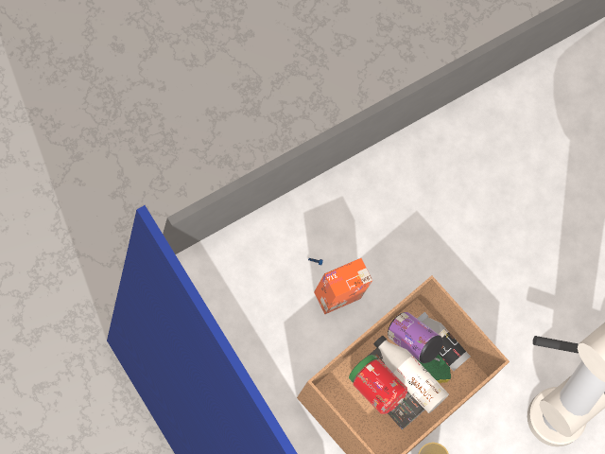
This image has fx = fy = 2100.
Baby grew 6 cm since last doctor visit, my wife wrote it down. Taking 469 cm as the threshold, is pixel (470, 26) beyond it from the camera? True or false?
True.

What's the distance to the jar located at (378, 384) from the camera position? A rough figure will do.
The distance from the camera to the jar located at (378, 384) is 458 cm.

